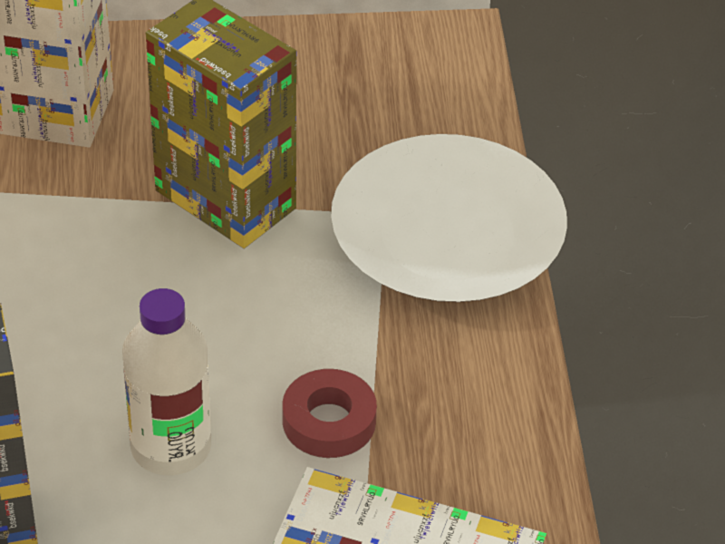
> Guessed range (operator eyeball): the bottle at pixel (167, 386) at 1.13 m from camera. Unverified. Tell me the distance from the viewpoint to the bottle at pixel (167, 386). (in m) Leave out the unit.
1.45
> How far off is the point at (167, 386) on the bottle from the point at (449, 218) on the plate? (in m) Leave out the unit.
0.34
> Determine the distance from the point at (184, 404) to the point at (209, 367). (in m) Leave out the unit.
0.12
